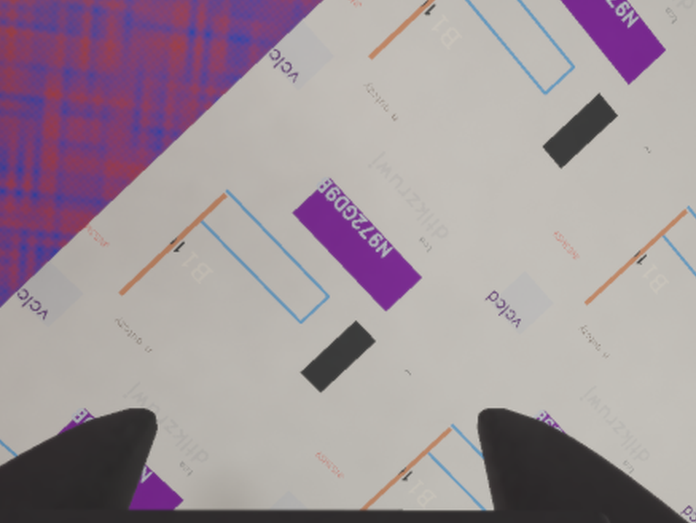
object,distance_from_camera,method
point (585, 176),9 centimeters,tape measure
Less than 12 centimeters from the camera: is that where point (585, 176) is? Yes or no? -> Yes.
